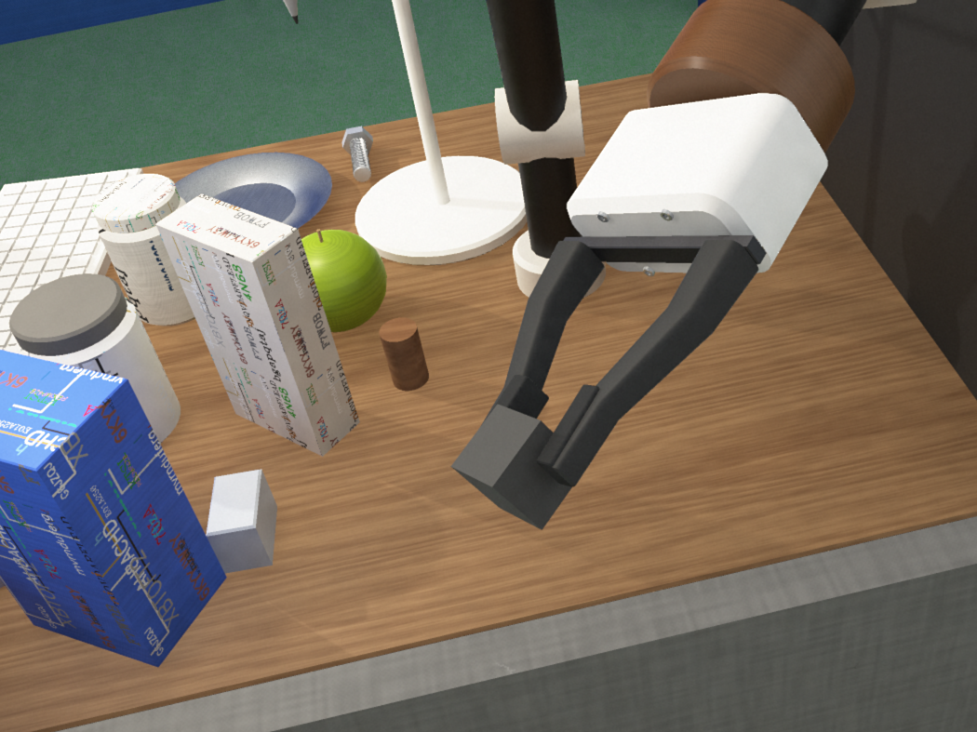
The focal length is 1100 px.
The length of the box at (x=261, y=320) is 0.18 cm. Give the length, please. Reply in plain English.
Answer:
That 0.18 cm doesn't fit this picture. I'd estimate 0.179 m.
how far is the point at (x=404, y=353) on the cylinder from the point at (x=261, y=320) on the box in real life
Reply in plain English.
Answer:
Estimated: 0.117 m.
